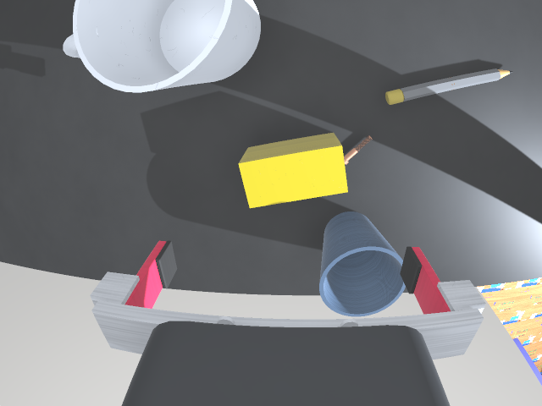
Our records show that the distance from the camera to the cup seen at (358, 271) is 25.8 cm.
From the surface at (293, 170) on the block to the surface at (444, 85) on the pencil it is 14.2 cm.
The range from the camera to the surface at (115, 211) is 28.4 cm.
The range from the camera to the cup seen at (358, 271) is 25.8 cm.
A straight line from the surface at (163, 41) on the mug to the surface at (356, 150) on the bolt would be 18.2 cm long.
